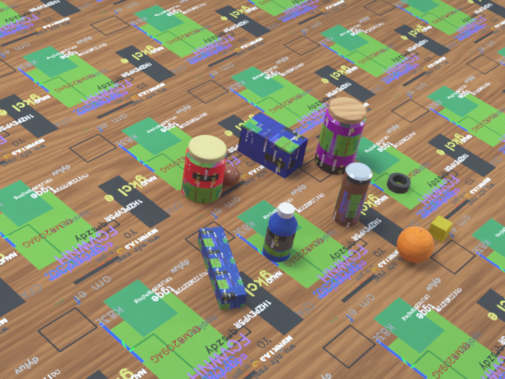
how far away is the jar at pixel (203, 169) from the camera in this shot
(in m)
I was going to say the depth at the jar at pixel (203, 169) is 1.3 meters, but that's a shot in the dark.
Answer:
1.75 meters from the camera.
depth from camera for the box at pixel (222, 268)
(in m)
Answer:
Its depth is about 1.64 meters.
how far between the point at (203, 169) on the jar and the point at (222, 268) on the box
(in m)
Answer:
Roughly 0.22 meters.
